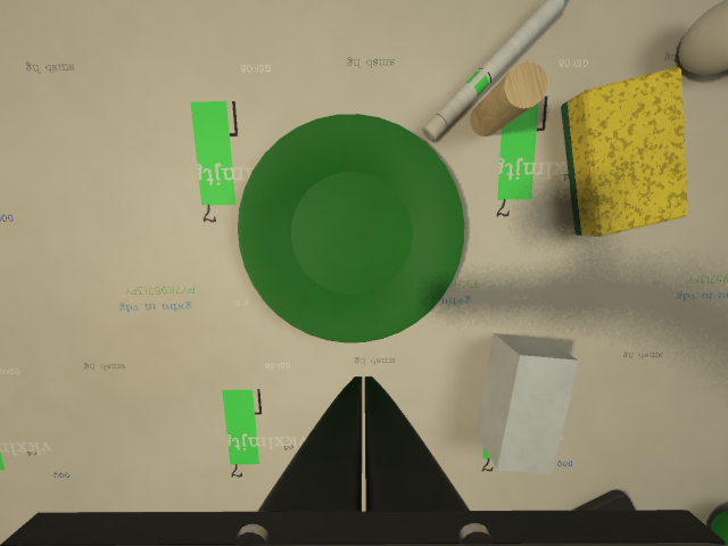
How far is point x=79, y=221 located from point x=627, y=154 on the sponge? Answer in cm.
43.8 cm

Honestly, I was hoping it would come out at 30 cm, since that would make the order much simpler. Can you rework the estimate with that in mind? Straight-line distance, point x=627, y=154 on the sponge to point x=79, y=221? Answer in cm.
43.8 cm

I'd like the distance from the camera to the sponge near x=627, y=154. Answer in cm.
20.9 cm

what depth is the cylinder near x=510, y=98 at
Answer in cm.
17.4 cm

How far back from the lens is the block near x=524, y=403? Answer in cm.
22.1 cm

